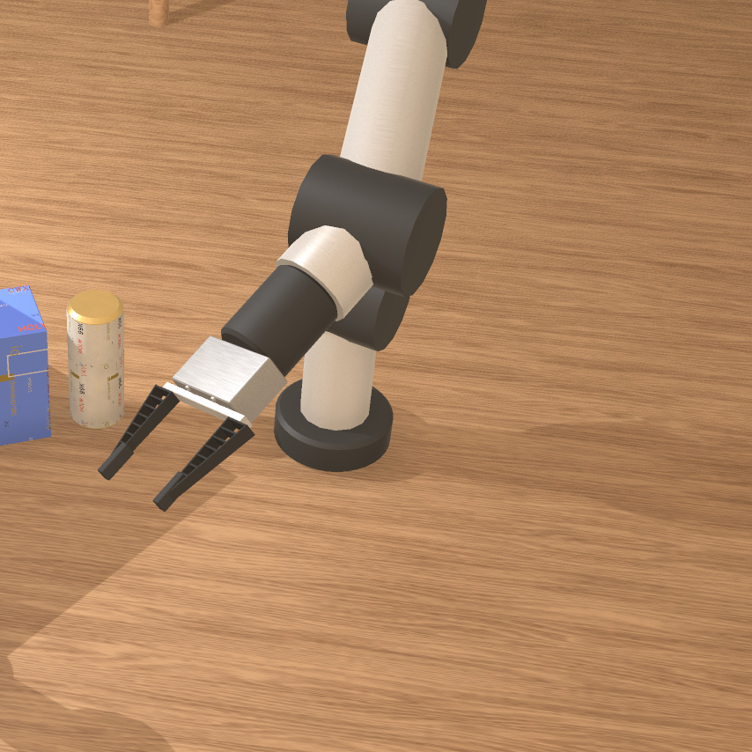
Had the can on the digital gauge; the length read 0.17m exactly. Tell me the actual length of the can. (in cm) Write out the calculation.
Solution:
Physical size ≈ 17.0 cm (given)
No estimate is needed, so the answer is 17.0 cm.
